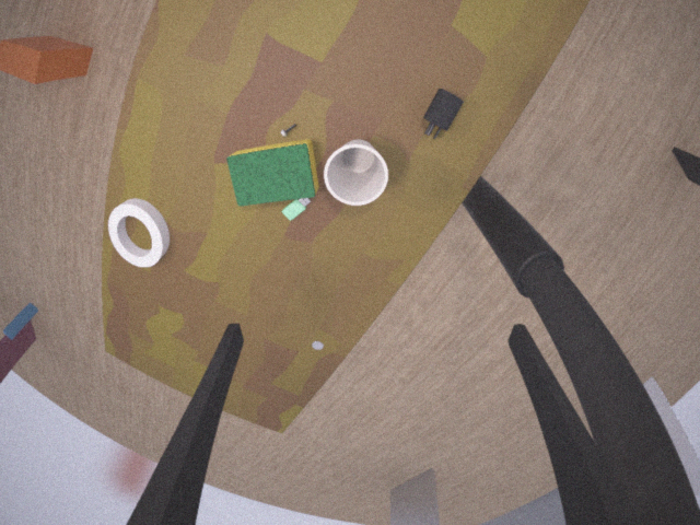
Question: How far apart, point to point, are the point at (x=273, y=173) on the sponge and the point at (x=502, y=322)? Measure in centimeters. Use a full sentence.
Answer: The vector from the point at (x=273, y=173) on the sponge to the point at (x=502, y=322) has a length of 160.2 centimeters.

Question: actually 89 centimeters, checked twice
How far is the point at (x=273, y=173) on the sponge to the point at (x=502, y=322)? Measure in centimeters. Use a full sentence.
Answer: Going straight from the point at (x=273, y=173) on the sponge to the point at (x=502, y=322) covers 89 centimeters.

